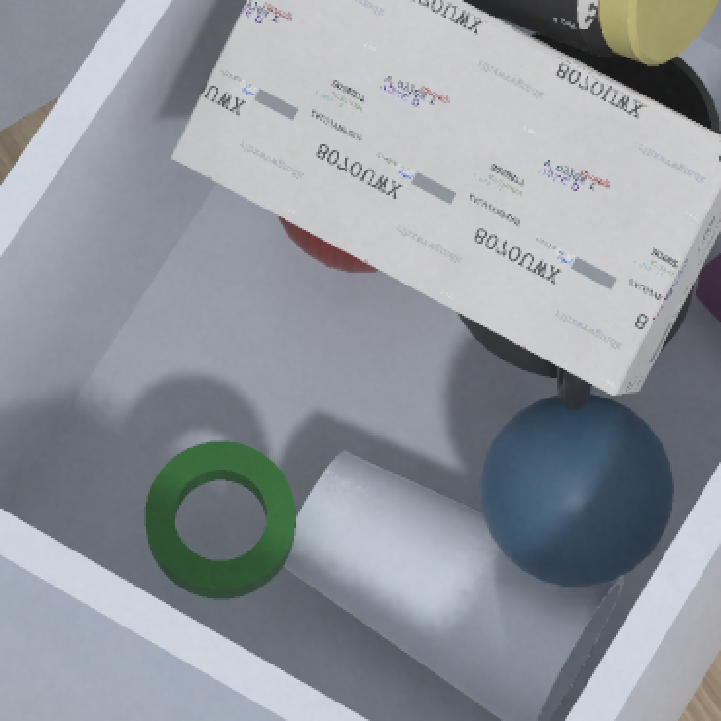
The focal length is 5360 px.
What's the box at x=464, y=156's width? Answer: 0.09 m
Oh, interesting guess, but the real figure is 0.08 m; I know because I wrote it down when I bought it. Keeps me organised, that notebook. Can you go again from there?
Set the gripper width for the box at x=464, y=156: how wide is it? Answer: 0.08 m
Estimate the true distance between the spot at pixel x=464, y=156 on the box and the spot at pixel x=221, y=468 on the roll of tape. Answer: 0.15 m
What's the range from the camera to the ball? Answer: 1.6 m
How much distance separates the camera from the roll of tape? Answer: 1.64 m
